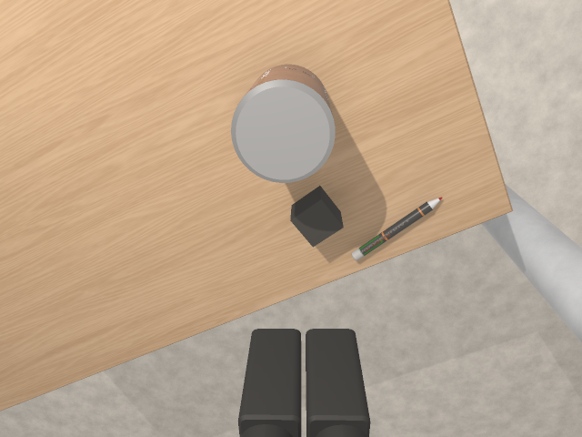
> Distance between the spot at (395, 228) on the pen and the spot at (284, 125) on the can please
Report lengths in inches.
roughly 7.8 inches
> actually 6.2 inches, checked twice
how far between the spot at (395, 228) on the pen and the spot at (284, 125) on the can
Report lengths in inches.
6.2 inches
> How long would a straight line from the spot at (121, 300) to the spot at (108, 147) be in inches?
I get 5.9 inches.
